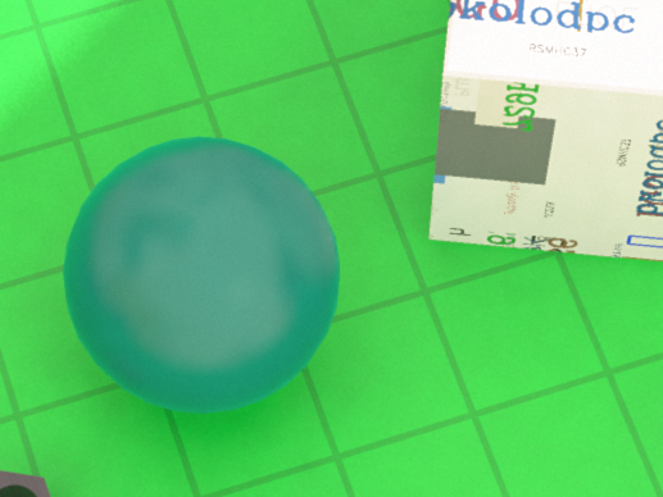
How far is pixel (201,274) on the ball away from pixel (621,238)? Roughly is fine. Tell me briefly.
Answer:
About 0.1 meters, straight-line.
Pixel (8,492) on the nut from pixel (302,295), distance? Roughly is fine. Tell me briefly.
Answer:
Looks like 0.08 meters.
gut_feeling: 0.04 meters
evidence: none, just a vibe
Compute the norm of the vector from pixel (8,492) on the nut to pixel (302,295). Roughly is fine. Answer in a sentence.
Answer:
My estimate is 0.08 meters.
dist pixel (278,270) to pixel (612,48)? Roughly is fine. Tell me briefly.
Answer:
Straight line: 0.08 meters.
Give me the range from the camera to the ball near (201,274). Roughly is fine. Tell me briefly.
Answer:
Somewhere near 0.51 meters.
